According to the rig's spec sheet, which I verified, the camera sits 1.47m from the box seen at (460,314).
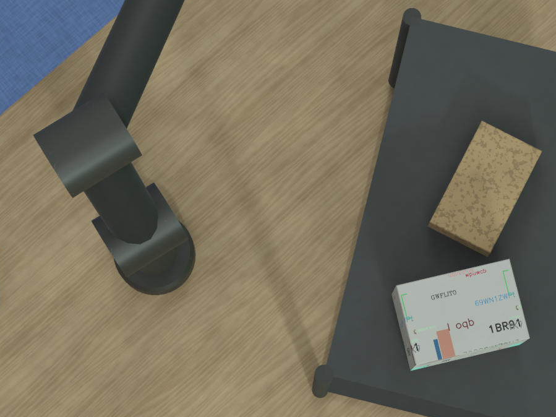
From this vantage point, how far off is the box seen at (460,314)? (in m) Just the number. 1.47
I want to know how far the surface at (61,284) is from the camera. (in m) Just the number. 1.81
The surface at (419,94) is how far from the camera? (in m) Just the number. 1.58
